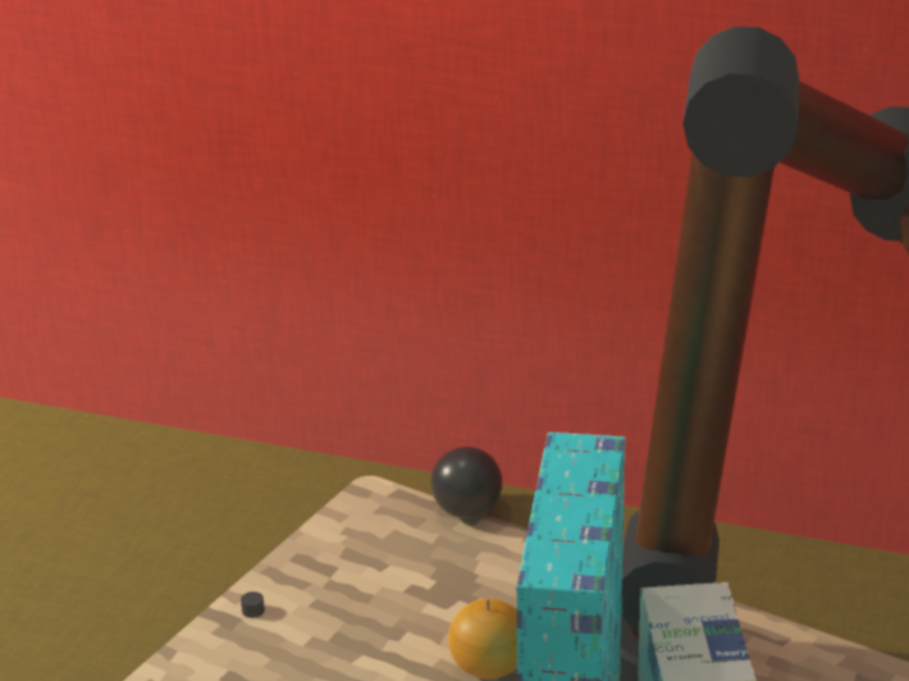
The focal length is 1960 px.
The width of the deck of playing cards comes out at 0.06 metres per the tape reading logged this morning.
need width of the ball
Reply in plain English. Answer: Something like 0.07 metres.
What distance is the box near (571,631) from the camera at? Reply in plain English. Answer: I'd estimate 1.31 metres.
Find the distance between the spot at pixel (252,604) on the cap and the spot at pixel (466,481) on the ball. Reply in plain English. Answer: That's roughly 0.22 metres.
